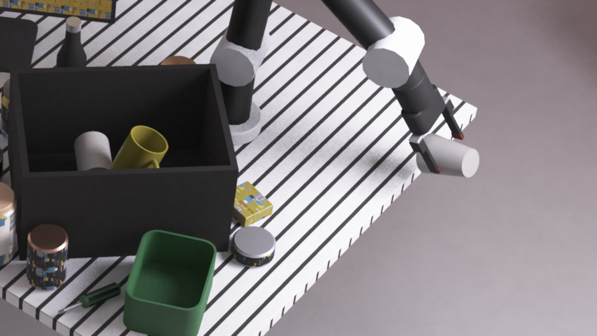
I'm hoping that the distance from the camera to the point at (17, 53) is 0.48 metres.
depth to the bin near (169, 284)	3.92 metres
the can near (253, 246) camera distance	3.97 metres
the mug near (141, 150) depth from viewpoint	3.91 metres
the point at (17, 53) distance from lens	4.33 metres
